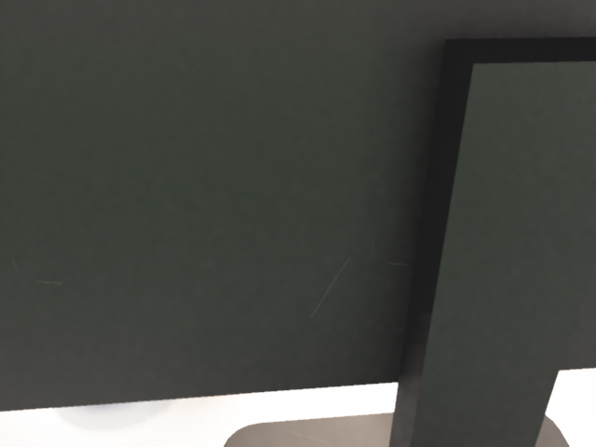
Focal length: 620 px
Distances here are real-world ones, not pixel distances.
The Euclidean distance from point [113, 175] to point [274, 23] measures 7cm.
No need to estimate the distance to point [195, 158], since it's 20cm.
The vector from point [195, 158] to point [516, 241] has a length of 11cm.
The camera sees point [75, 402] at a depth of 25cm.
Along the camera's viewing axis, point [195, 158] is 20cm out.
